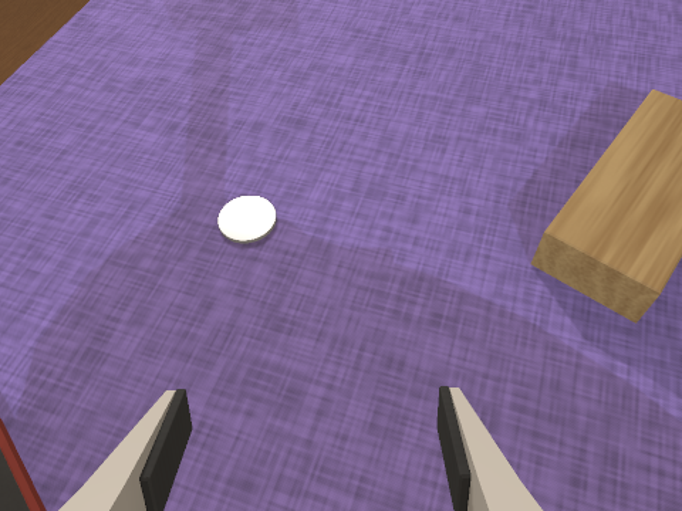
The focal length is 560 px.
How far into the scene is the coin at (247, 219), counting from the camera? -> 0.239 metres
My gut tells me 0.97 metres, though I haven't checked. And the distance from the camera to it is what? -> 0.239 metres
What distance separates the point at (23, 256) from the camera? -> 0.235 metres
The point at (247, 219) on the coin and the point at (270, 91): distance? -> 0.087 metres
